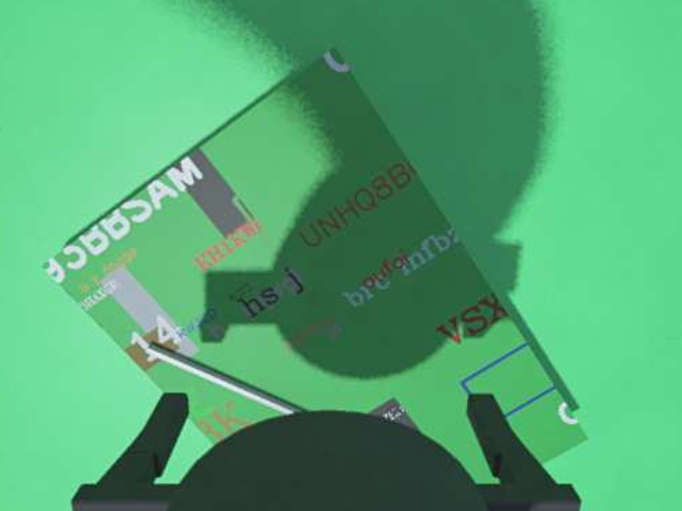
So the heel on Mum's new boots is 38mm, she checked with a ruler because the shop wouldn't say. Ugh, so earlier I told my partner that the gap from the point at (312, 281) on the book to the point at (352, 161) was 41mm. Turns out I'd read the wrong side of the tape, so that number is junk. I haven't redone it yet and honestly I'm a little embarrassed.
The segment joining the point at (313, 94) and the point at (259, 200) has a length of 43mm.
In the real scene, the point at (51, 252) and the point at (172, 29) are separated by 103mm, point to point.
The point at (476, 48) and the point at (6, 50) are 173mm apart.
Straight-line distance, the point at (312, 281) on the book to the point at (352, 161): 49mm.
